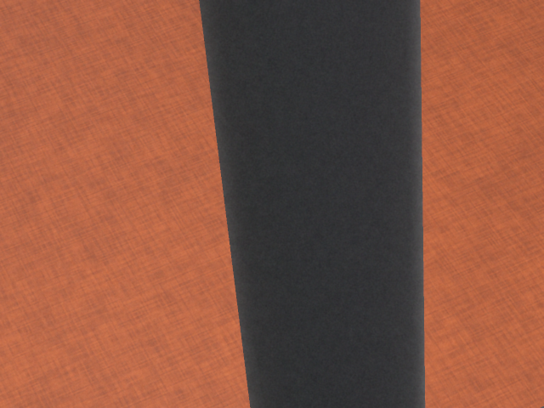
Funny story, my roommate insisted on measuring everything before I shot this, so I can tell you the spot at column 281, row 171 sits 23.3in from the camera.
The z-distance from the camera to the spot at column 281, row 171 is 23.3in.
